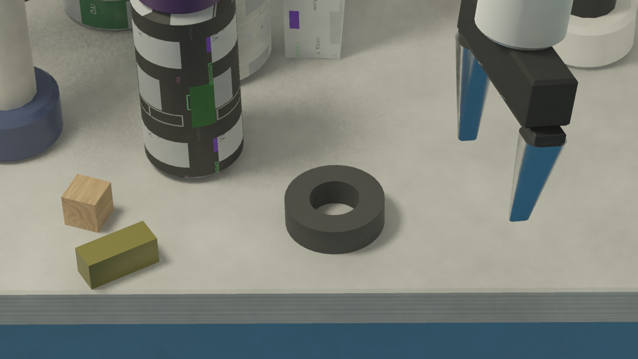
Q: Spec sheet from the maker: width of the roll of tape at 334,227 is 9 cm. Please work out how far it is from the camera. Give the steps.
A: Actual size ≈ 9.0 cm, as given
Edges: (284, 209), (384, 209)
Size in pixels = 384 - 284 = 100 px
Focal length ≈ 2150 px
Distance = focal length * actual size / size in pixels = 2150 * 9.0 / 100 = 193.5 cm
